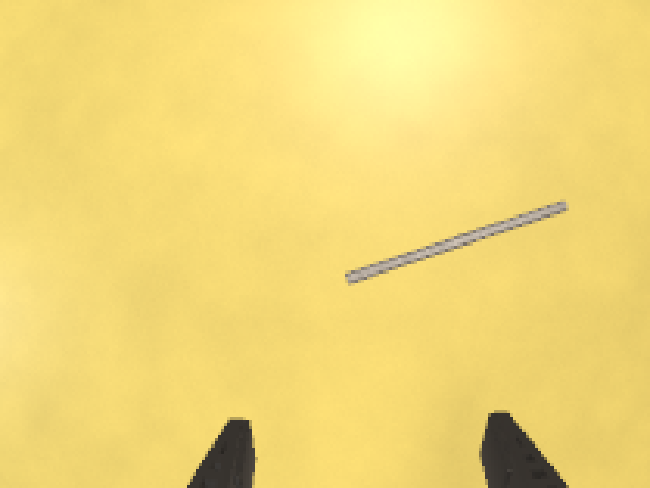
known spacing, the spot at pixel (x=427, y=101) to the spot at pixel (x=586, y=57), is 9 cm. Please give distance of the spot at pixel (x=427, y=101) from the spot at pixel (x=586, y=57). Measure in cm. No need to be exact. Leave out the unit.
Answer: 9
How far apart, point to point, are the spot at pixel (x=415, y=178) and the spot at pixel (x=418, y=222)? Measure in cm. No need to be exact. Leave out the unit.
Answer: 2
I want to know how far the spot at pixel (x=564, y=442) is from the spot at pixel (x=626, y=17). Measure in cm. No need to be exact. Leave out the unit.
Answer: 23
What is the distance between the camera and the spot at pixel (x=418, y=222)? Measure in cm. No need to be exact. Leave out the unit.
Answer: 24
